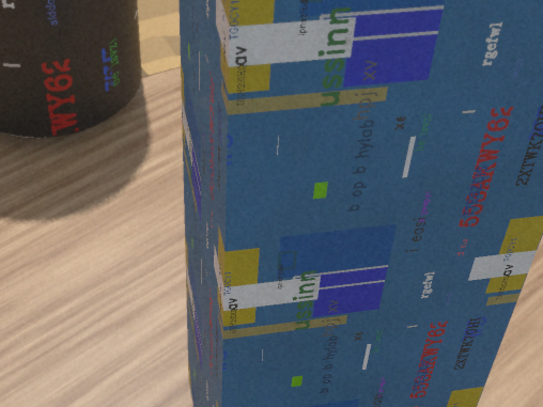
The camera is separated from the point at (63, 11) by 13.6 in.
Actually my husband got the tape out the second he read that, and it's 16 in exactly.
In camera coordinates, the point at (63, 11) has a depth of 16 in.
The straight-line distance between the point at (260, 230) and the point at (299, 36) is 1.9 in.
